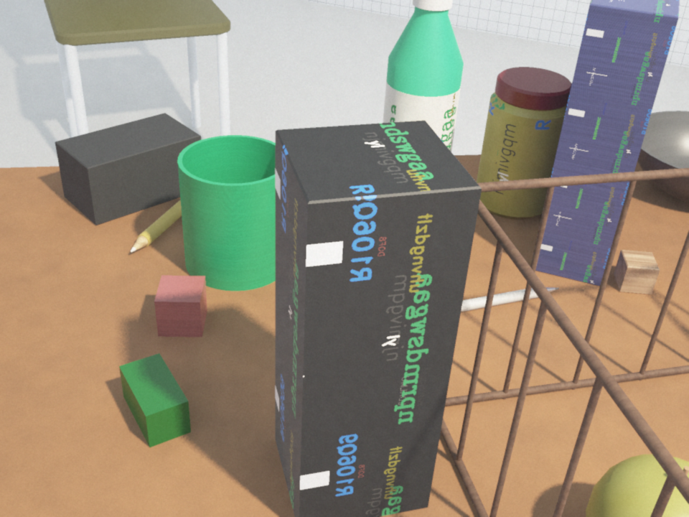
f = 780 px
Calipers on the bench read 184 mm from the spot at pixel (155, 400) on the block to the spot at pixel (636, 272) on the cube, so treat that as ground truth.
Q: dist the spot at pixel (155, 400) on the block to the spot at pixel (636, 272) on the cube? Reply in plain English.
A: 184 mm, going by the figure you gave.
